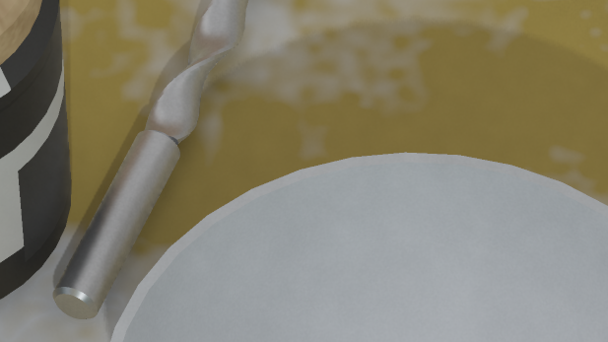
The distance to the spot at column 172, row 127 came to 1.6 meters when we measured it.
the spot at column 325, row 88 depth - 1.63 meters
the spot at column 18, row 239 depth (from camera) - 1.54 meters
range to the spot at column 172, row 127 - 1.6 meters
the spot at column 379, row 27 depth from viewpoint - 1.65 meters
